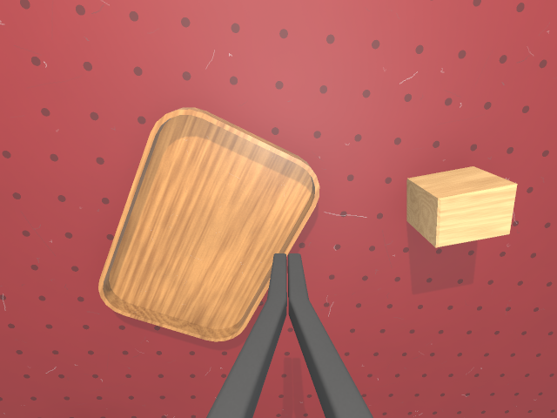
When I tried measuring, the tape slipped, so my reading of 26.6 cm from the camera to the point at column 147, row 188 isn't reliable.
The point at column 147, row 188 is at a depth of 20.7 cm.
